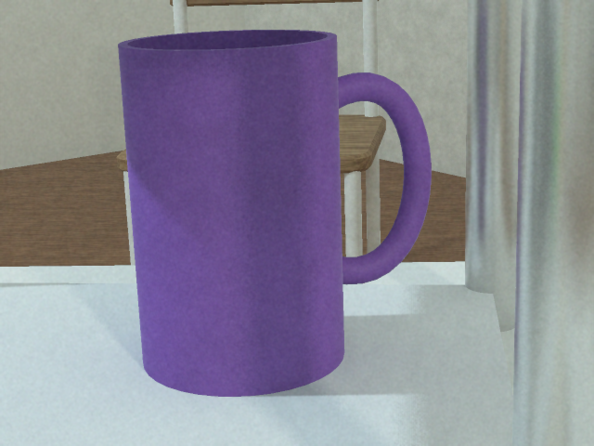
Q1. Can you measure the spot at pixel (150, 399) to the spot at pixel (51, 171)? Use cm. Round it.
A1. ~368 cm

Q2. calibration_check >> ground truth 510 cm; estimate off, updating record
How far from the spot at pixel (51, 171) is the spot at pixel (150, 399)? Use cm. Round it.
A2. I get 510 cm.

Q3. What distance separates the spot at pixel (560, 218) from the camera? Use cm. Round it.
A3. 25 cm.

